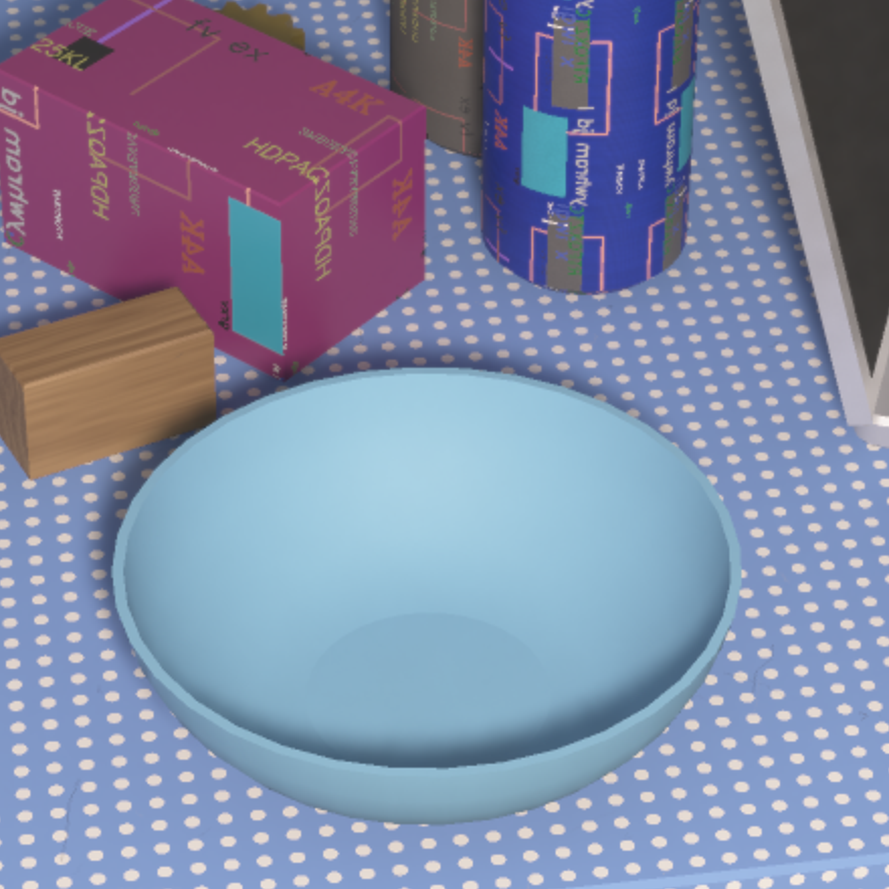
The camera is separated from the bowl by 43.6 in.
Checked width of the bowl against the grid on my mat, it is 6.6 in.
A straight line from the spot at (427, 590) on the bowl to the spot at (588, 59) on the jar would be 7 in long.
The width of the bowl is 6.6 in.
